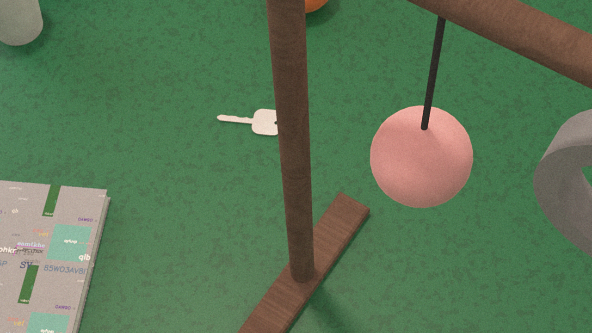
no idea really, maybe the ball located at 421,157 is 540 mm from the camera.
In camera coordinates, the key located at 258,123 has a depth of 837 mm.
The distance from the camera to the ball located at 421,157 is 474 mm.
